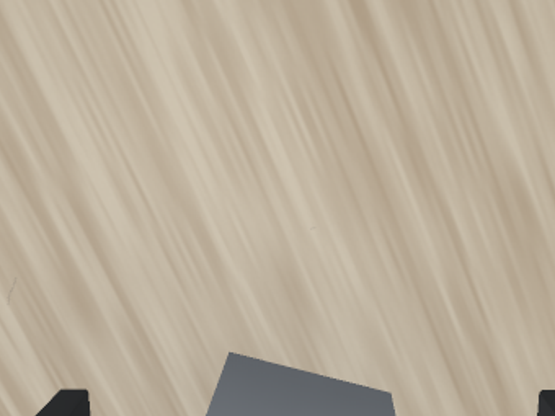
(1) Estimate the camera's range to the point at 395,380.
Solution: 9.8 centimetres
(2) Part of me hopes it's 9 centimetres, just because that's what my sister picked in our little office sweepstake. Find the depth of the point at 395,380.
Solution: 9.8 centimetres
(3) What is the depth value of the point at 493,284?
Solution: 9.2 centimetres
